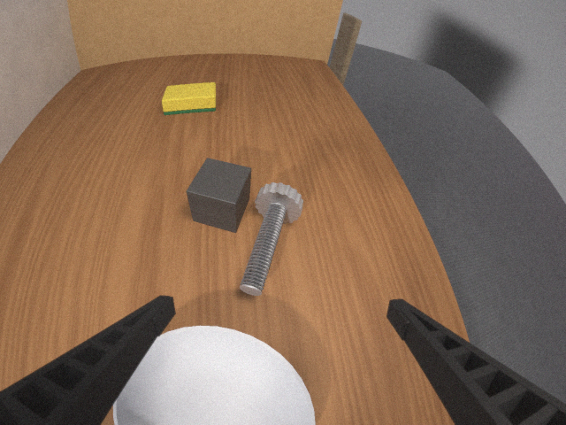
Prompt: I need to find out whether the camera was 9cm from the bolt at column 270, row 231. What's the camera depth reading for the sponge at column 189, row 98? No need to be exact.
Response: Relative to the camera, the sponge at column 189, row 98 sits at a depth of 36cm.

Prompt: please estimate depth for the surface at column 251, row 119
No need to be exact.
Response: The depth at the surface at column 251, row 119 is 39cm.

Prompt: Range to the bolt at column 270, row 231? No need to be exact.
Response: The camera sees the bolt at column 270, row 231 at a depth of 23cm.

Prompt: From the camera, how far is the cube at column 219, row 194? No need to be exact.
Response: Seen from the camera, the cube at column 219, row 194 lies at a depth of 22cm.

